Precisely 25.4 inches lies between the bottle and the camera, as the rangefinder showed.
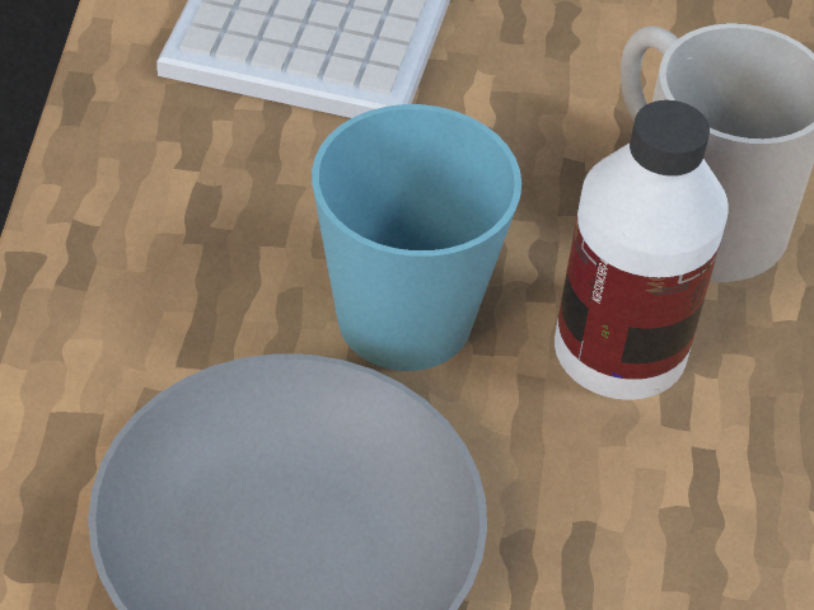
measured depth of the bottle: 25.4 inches
